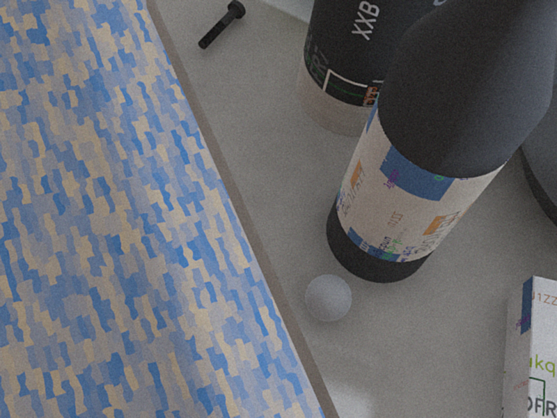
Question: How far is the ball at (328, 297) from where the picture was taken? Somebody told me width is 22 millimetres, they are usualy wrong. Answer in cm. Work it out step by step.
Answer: Actual size ≈ 2.9 cm
Edges: (305, 297), (351, 297)
Apparent size = 351 - 305 = 46 px
Focal length ≈ 670 px
Distance = focal length × actual size / apparent size = 670 × 2.9 / 46 = 42.2 cm
